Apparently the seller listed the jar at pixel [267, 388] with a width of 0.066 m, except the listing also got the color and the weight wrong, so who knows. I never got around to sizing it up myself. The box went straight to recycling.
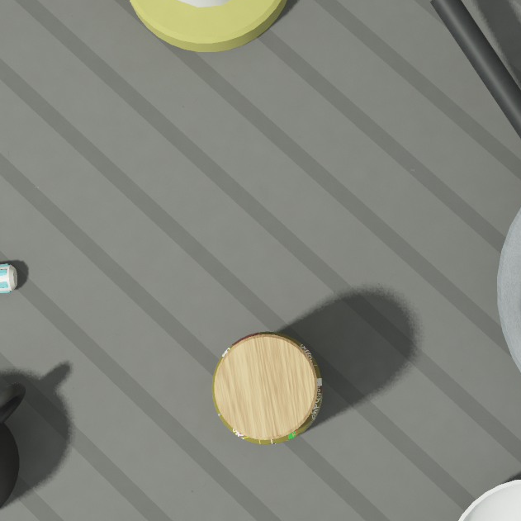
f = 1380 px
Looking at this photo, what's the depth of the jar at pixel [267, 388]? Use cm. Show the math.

Actual span: about 7.9 cm
Edge pixels: (211, 388), (322, 388)
Span in pixels = 322 - 211 = 111 px
Depth = focal length * actual span / span in pixels = 1380 * 7.9 / 111 = 98.2 cm
